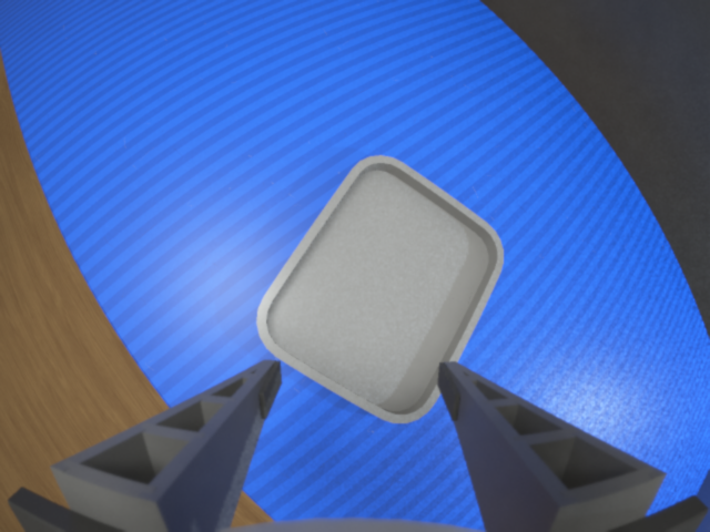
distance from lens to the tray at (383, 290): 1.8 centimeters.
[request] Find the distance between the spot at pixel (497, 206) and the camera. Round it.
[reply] 29 centimeters
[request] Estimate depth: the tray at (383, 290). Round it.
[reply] I think there's been a mix-up: it looks like 25 centimeters, not 1.8 centimeters.
